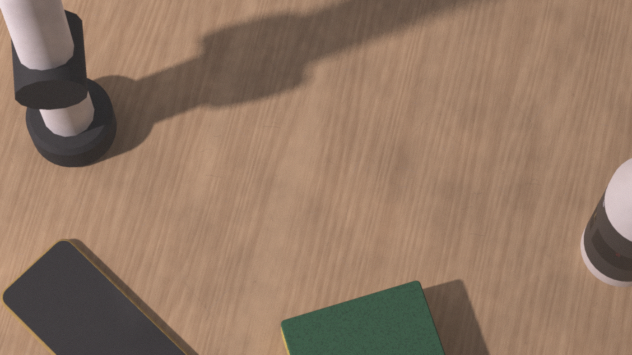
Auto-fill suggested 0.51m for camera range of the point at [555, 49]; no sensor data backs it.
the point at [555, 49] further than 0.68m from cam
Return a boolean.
True

